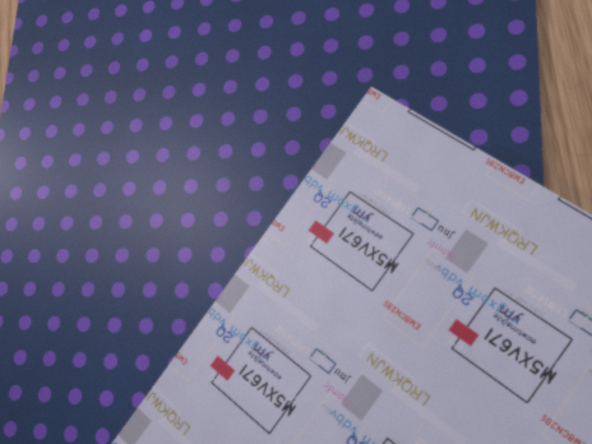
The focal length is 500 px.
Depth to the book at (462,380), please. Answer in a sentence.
The book at (462,380) is at a depth of 0.132 m.

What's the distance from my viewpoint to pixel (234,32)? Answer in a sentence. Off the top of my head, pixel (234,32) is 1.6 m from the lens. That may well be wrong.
The depth of pixel (234,32) is 0.21 m.

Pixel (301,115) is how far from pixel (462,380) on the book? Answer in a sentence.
The 3D distance between pixel (462,380) on the book and pixel (301,115) comes to 0.112 m.

